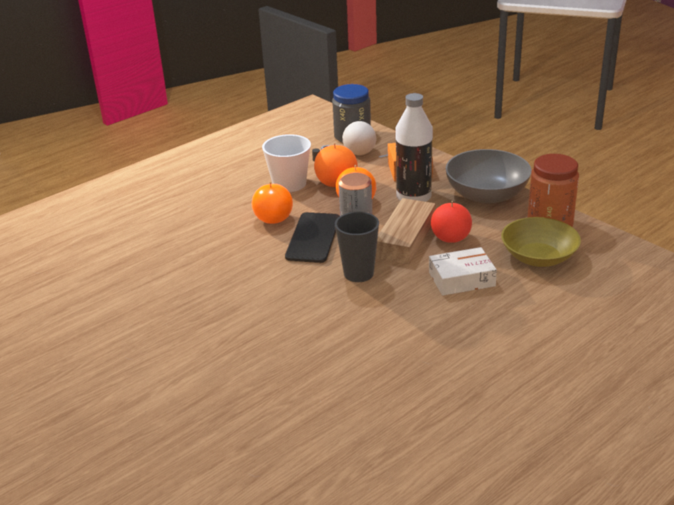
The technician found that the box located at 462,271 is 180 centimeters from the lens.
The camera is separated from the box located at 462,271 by 180 centimeters.
